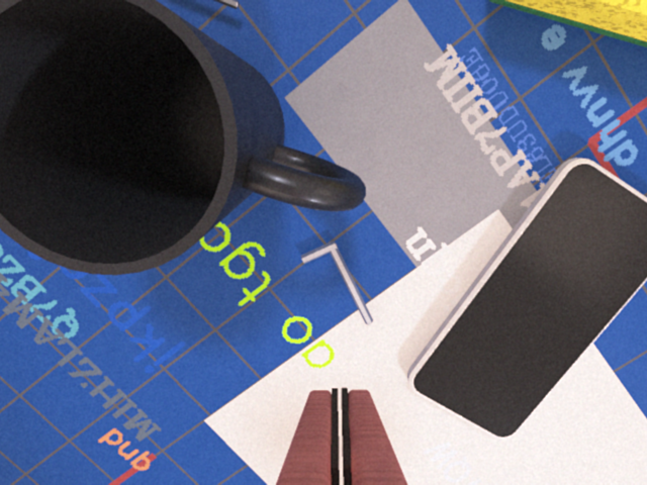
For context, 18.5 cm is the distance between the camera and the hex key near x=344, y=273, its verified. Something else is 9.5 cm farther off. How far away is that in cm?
28 cm
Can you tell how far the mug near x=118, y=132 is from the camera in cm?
15.3 cm
